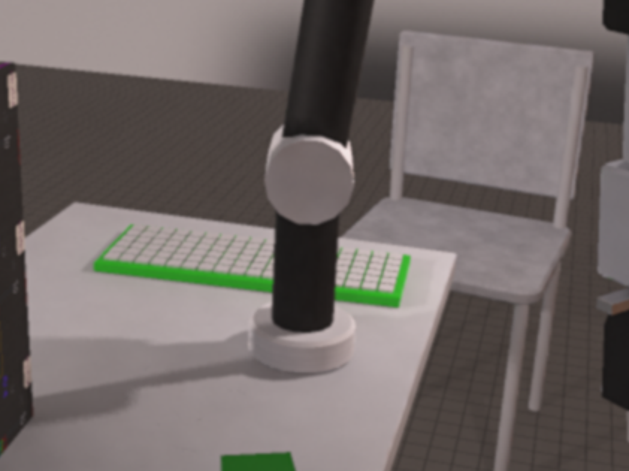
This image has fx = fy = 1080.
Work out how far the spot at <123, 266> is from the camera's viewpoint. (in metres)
1.246 m.
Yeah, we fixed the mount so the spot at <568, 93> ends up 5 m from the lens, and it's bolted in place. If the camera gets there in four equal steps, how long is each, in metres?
1.25 m.
